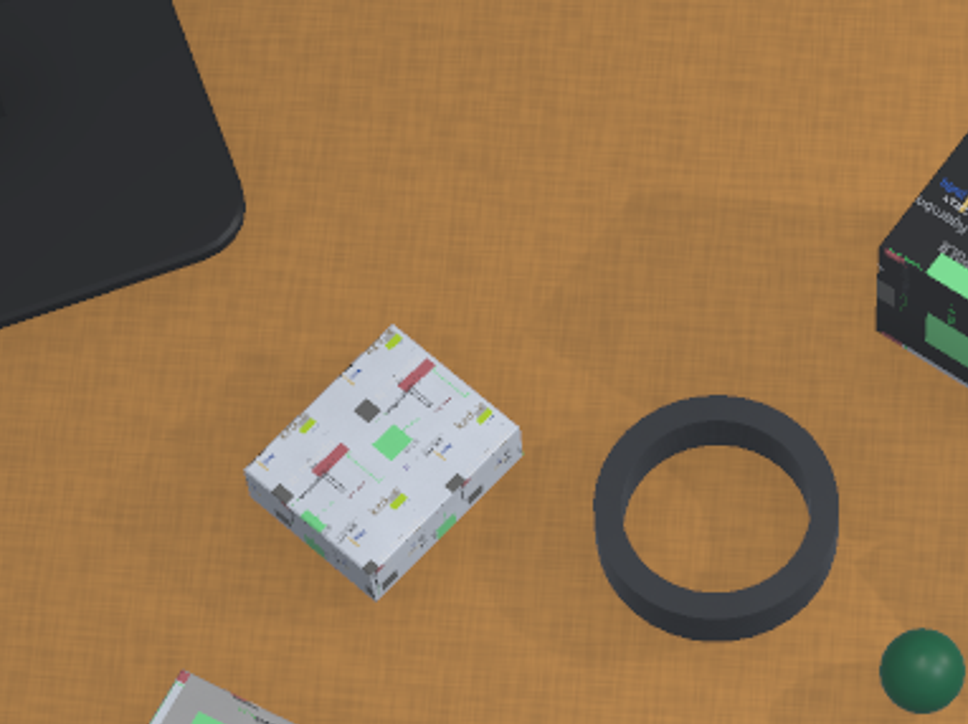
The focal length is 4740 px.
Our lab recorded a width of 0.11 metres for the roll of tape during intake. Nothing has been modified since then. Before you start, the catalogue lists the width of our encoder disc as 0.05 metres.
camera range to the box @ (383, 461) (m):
2.15
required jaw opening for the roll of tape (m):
0.11
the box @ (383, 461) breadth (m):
0.1
